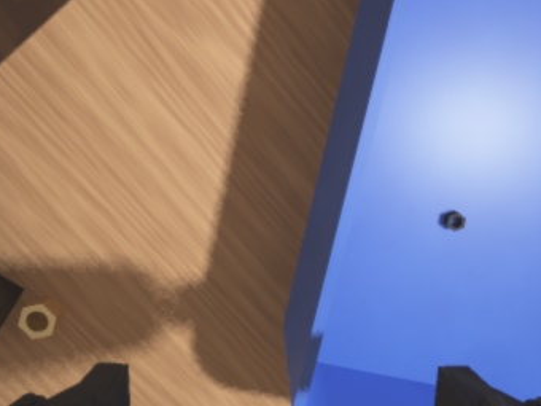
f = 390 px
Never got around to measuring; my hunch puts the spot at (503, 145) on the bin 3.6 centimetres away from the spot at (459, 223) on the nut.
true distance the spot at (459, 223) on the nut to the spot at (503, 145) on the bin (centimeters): 4.9
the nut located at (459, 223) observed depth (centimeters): 22.1
